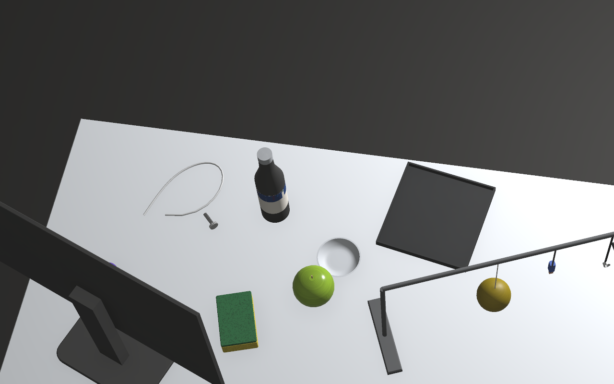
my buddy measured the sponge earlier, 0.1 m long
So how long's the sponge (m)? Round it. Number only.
0.1
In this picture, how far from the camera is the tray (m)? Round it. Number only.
2.3
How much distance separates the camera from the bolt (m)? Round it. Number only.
2.3
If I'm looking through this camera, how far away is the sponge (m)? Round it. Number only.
2.2
